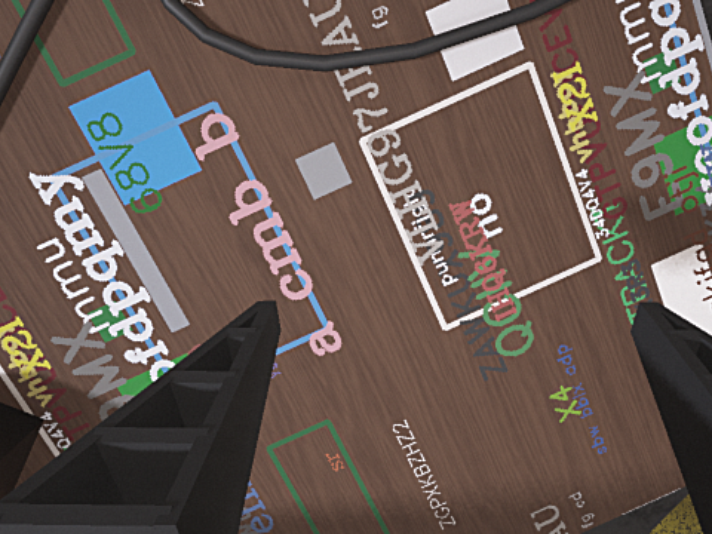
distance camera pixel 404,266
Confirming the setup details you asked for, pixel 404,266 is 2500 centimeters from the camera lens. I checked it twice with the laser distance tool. Roughly 27.4 centimeters. The 2500 centimeters figure must have the wrong number or unit.
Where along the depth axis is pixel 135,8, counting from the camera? about 24.7 centimeters
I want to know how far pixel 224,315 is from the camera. about 27.8 centimeters
